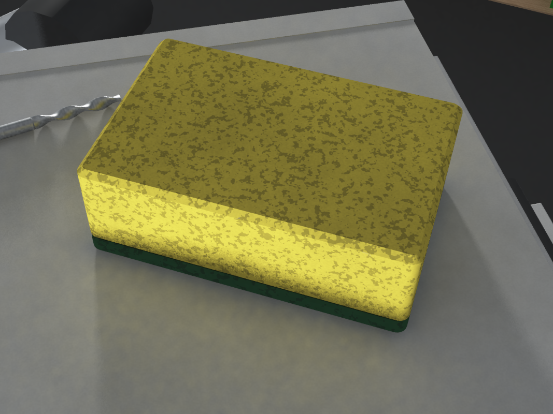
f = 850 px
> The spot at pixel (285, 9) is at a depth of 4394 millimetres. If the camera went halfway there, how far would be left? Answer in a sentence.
It works out to 2197 millimetres.
